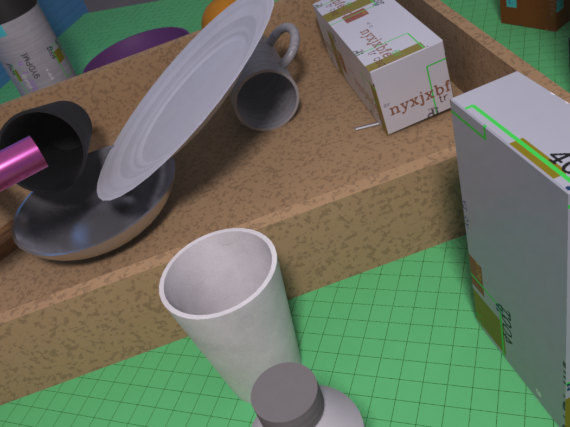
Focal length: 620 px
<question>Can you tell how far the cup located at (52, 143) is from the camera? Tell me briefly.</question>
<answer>It's roughly 67.7 cm from the lens.</answer>
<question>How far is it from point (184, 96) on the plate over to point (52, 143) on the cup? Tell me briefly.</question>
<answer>That's roughly 17.3 cm.</answer>
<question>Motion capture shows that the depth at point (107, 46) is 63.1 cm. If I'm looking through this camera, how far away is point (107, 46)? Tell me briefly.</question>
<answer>63.1 cm from the camera.</answer>
